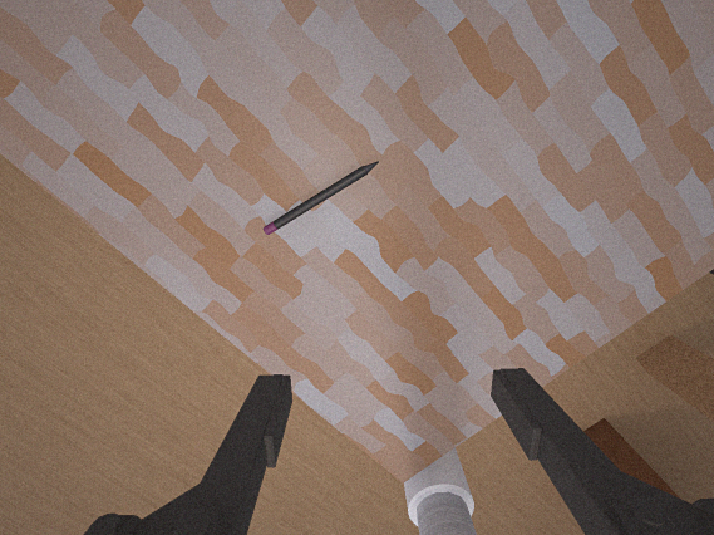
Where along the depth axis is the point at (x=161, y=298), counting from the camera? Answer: 51.6 inches
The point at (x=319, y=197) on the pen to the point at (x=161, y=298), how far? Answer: 47.7 inches
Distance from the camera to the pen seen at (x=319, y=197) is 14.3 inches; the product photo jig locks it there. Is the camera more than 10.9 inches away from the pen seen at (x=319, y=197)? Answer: yes
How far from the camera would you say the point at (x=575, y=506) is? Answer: 2.8 inches
